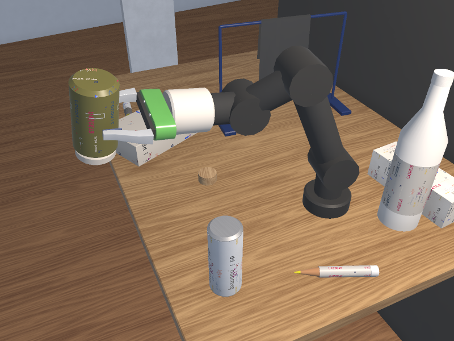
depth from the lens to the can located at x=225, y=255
about 0.622m
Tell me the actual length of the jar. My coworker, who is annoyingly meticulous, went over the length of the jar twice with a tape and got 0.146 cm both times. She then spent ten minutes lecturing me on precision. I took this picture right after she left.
It looks closer to 0.146m, so I'd double-check that 0.146 cm.
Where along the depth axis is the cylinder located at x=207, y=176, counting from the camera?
about 0.904m
